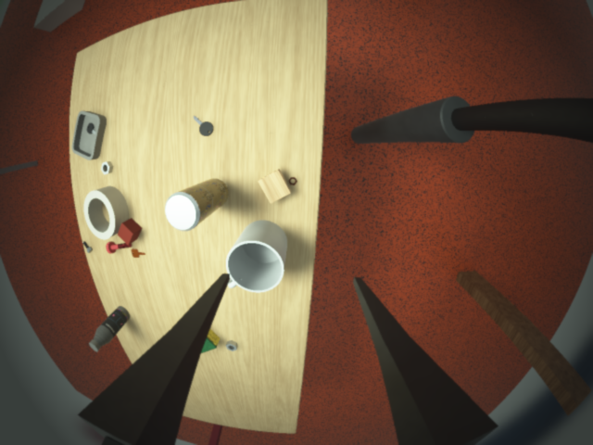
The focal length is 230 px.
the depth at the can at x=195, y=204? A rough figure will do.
The camera is 27 centimeters from the can at x=195, y=204.
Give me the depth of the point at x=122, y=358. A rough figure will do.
176 centimeters.
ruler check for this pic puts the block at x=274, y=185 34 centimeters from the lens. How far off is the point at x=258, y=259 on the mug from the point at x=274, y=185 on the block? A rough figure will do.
14 centimeters
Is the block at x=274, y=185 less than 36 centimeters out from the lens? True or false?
True.
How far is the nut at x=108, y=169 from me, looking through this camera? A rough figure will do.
34 centimeters from the camera.
